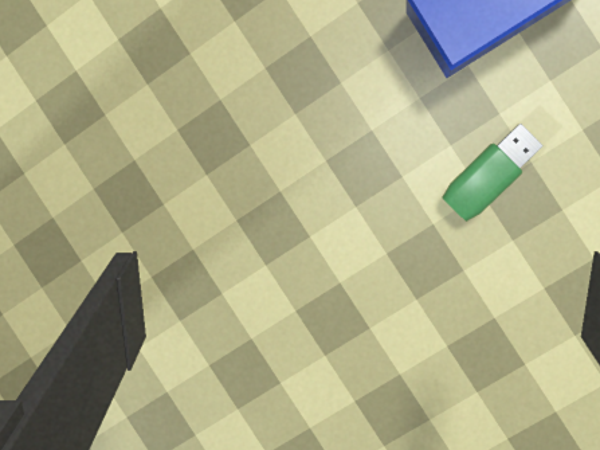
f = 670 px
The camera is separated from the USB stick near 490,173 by 24.9 centimetres.
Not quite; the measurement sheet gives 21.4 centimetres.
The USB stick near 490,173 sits 21.4 centimetres from the camera.
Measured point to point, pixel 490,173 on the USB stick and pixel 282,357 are 9.7 centimetres apart.
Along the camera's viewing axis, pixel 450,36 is 19.4 centimetres out.
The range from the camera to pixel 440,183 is 22.5 centimetres.
